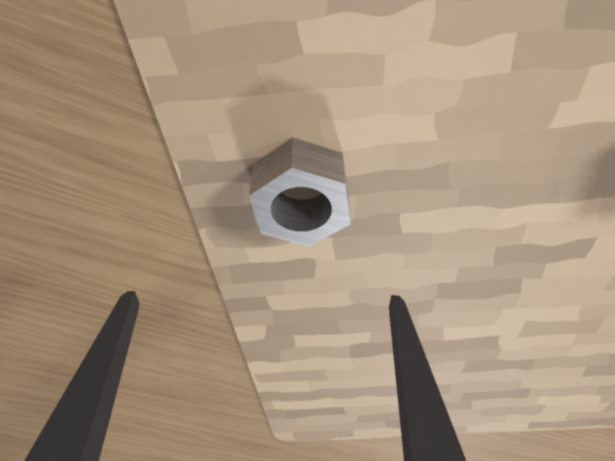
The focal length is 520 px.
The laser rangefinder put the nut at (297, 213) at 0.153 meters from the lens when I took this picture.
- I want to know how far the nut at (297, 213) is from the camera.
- 0.153 meters
